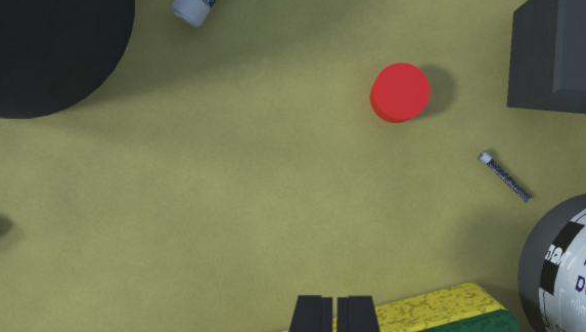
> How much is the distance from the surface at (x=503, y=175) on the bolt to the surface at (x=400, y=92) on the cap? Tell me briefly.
The distance is about 4.5 cm.
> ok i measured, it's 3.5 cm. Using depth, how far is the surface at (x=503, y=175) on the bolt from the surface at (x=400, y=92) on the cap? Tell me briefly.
It comes to 3.5 cm.
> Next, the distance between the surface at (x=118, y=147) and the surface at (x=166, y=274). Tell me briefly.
3.5 cm
